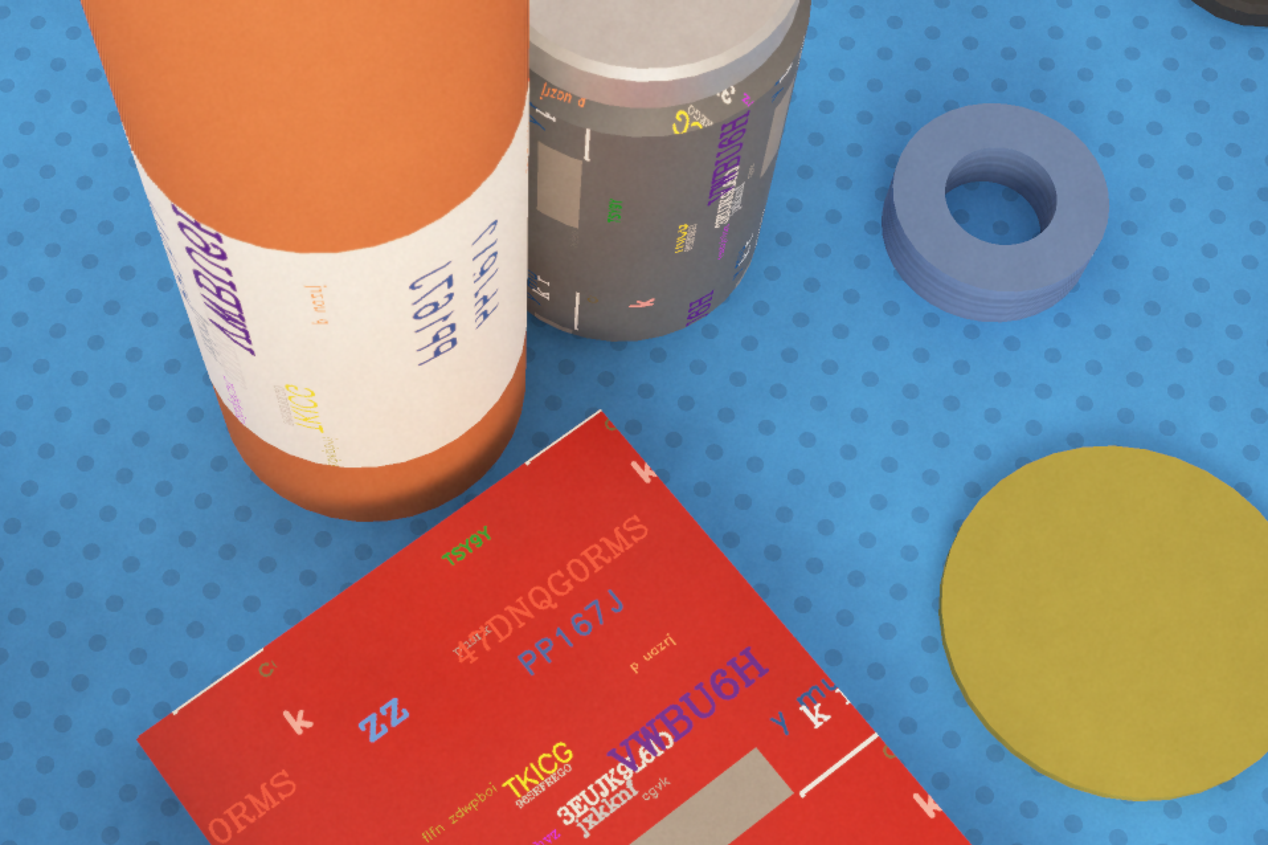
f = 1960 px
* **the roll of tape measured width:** 61mm
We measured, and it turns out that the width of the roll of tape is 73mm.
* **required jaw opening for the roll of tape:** 73mm
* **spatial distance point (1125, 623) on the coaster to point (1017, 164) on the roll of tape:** 167mm
